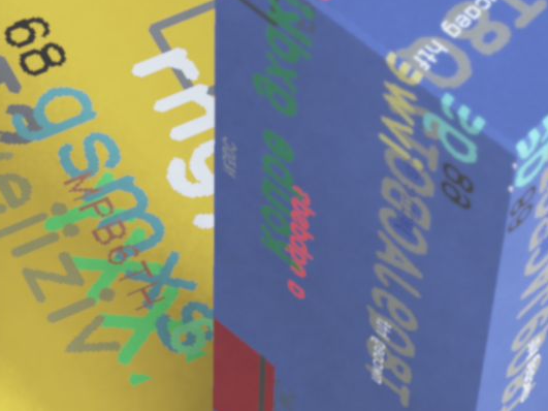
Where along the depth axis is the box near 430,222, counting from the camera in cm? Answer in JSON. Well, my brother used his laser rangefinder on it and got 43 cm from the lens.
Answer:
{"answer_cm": 43}
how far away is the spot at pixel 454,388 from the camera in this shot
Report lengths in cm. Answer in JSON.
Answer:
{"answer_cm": 46.1}
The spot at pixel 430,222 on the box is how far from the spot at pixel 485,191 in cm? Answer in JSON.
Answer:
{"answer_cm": 2}
